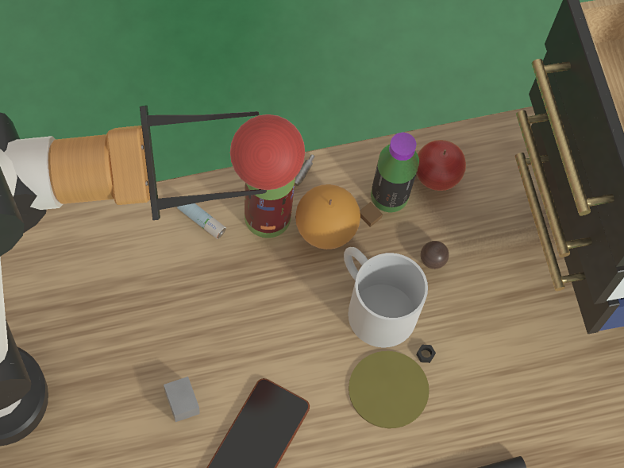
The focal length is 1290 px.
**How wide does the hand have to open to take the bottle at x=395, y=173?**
About 0.05 m.

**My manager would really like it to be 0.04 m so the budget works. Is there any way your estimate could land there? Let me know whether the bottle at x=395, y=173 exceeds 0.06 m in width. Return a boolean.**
False

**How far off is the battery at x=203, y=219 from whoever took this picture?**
Somewhere near 1.59 m.

